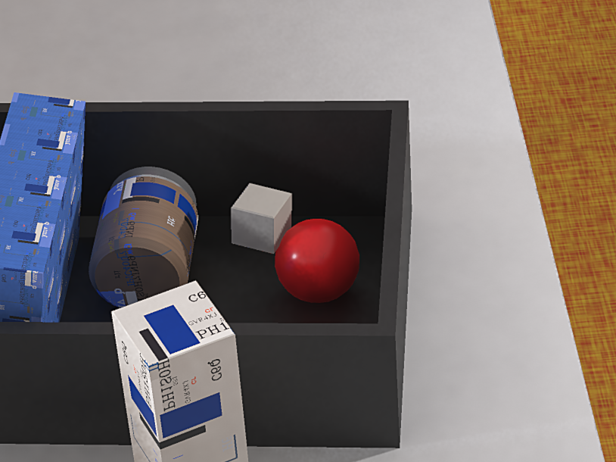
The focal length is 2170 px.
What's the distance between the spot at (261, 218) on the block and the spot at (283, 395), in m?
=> 0.18 m
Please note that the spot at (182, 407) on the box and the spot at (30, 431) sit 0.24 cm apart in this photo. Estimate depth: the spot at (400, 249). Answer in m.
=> 1.73 m
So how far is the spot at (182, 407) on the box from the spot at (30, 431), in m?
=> 0.24 cm can't be right. It looks like about 0.24 m.
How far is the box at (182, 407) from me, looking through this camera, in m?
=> 1.53 m
